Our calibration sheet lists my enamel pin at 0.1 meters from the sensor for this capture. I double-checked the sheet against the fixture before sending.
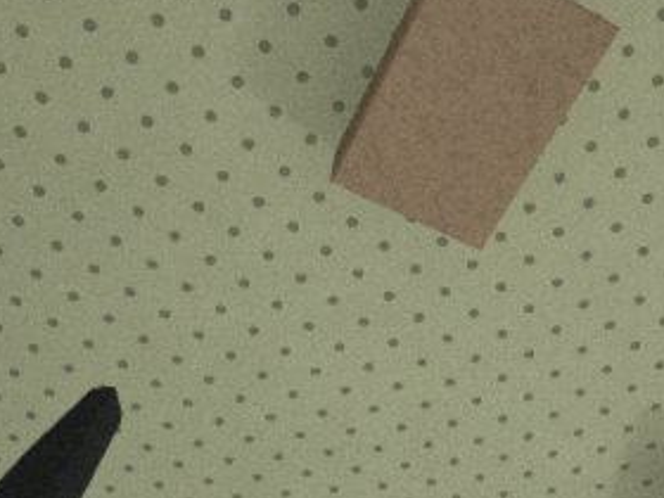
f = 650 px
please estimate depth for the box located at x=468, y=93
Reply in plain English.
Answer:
About 0.153 meters.
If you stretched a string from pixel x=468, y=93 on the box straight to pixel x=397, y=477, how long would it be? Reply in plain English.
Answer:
Roughly 0.152 meters in a straight line.
